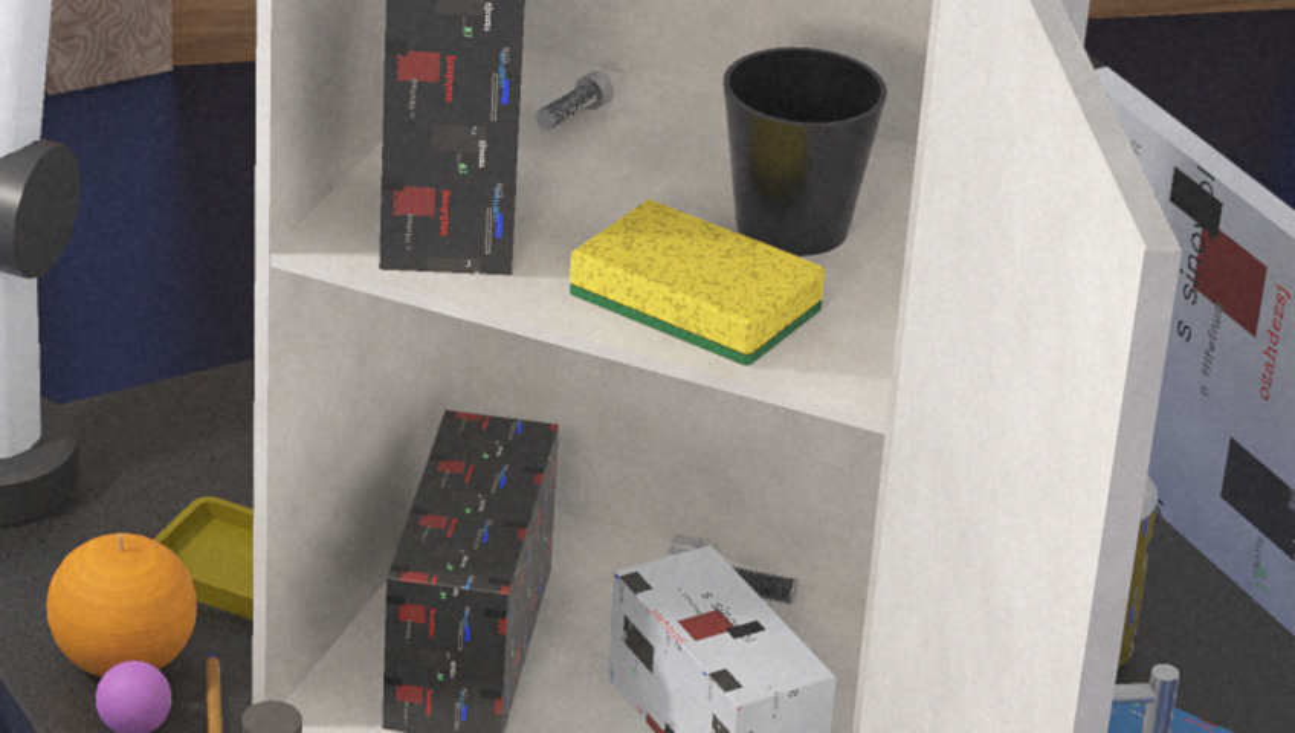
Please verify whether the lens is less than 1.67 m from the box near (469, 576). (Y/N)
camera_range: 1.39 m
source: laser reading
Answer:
Y
